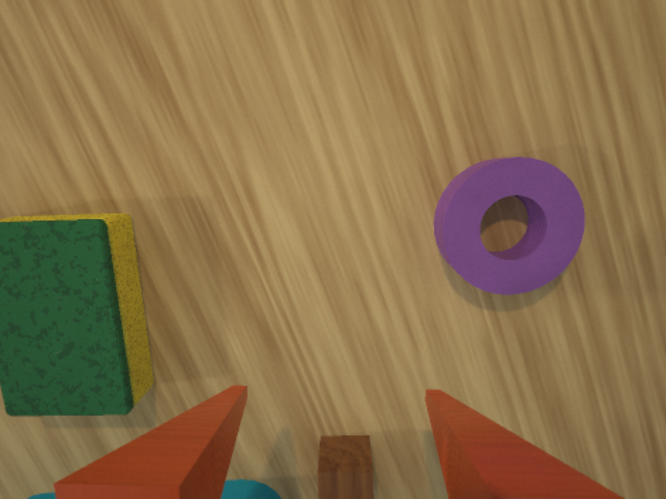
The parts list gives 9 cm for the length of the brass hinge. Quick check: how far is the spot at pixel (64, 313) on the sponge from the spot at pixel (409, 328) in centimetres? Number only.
18
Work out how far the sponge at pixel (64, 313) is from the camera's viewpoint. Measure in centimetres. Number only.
19
